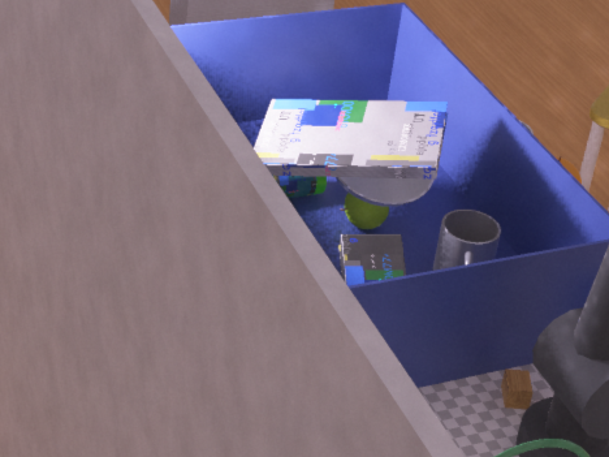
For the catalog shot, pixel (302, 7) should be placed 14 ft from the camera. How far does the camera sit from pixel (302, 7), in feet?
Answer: 12.6 ft.
